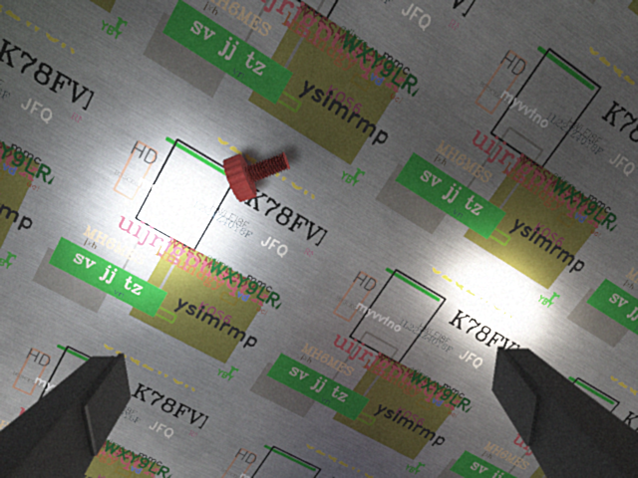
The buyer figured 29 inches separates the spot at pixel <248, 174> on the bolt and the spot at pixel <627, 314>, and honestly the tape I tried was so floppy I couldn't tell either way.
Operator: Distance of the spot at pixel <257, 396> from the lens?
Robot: Around 13.3 inches
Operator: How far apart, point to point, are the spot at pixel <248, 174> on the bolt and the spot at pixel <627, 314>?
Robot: Around 11.7 inches
